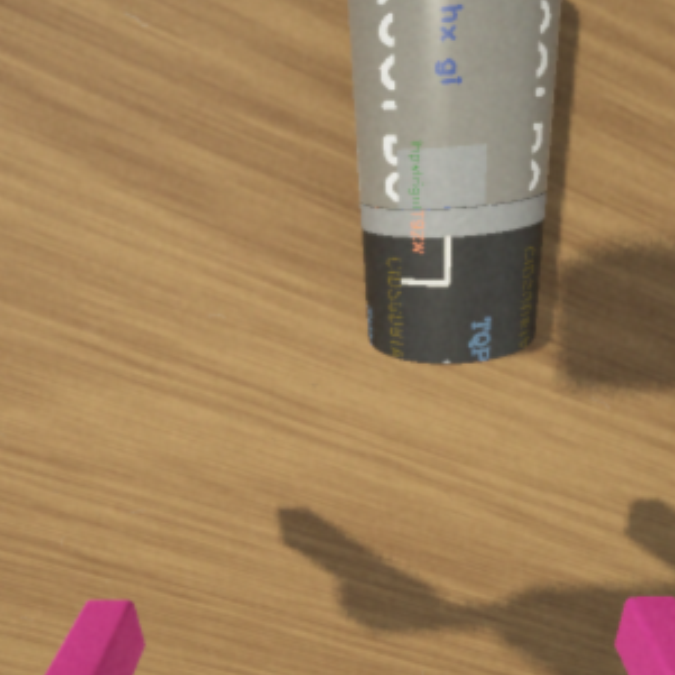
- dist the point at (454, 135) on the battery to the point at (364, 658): 15 centimeters
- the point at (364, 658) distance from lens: 18 centimeters
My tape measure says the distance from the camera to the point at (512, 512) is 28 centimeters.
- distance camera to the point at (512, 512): 28 centimeters
